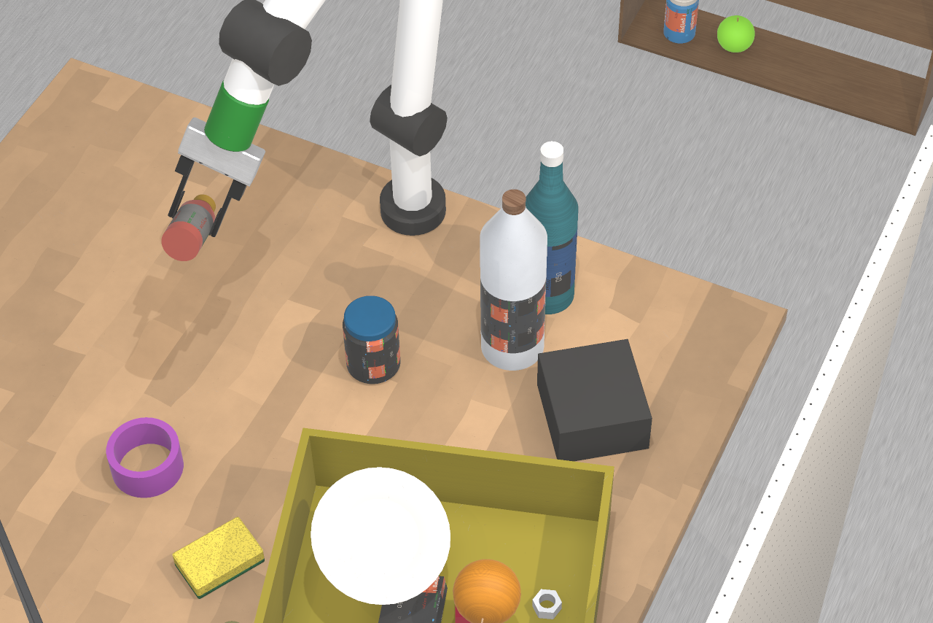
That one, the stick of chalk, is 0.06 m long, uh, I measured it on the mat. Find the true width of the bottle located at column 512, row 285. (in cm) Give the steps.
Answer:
Depth ≈ 260.7 cm
Opposite edges: (480, 279), (545, 279)
Apparent size = 545 - 480 = 65 px
Focal length ≈ 1980 px
Actual size = depth · apparent size / focal length = 260.7 · 65 / 1980 = 8.6 cm
